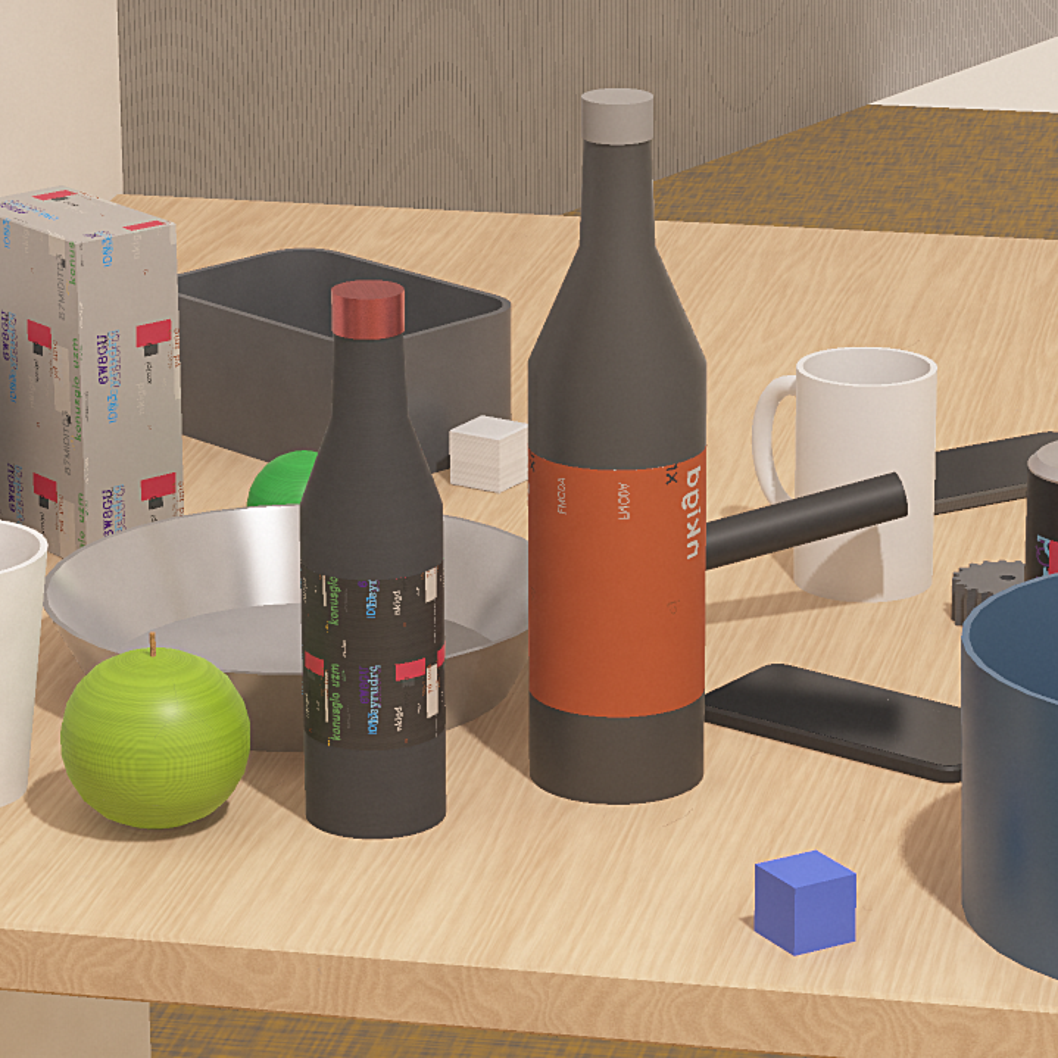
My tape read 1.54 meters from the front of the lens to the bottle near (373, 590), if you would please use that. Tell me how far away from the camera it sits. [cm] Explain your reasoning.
Distance = 154.0 cm (your figure)
There's nothing to calculate: the depth is 154.0 cm.
